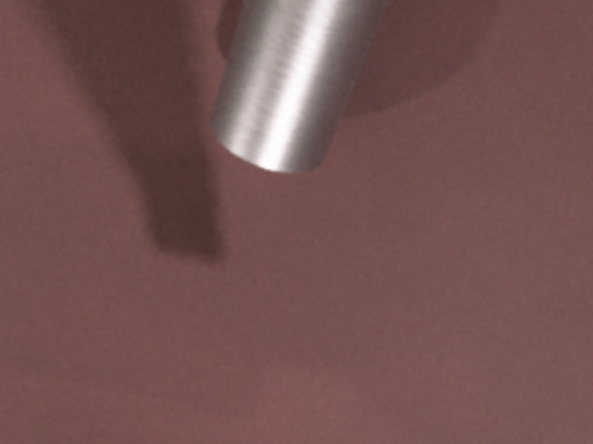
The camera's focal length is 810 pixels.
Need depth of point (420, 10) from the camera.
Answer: The range from the camera to point (420, 10) is 9.4 centimeters.
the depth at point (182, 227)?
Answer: The distance from the camera to point (182, 227) is 11.8 centimeters.
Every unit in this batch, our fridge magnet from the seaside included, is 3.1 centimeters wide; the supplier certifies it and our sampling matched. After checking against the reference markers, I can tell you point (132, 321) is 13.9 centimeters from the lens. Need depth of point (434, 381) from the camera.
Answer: In camera coordinates, point (434, 381) has a depth of 13 centimeters.
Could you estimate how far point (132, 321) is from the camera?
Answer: Along the camera's viewing axis, point (132, 321) is 13.9 centimeters out.
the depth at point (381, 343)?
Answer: The range from the camera to point (381, 343) is 12.8 centimeters.
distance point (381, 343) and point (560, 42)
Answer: Straight-line distance, point (381, 343) to point (560, 42): 5.4 centimeters.
